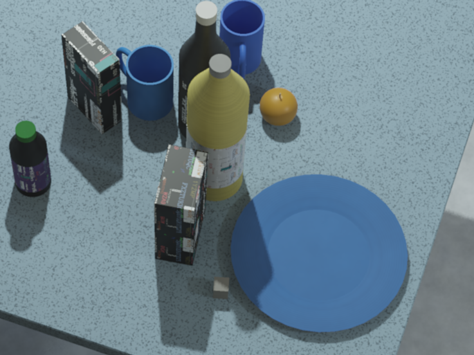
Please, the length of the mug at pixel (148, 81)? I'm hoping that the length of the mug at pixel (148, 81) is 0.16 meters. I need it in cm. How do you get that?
Distance ≈ 246.3 cm
Edges: (143, 45), (149, 120)
Size in the image = √((149 − 143)² + (120 − 45)²) = 75 px
Focal length ≈ 1590 px
Real size = distance × size in the image ÷ focal length = 246.3 × 75 ÷ 1590 = 11.6 cm
